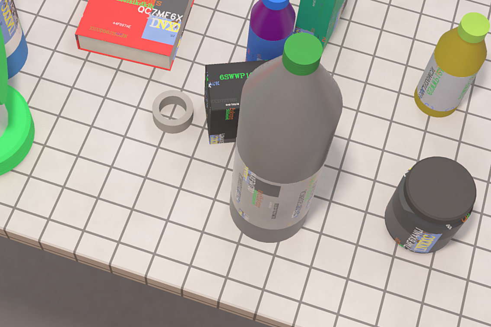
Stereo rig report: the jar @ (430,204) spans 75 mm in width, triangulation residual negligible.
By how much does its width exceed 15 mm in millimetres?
60 mm
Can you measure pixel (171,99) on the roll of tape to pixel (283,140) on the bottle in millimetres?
about 300 mm
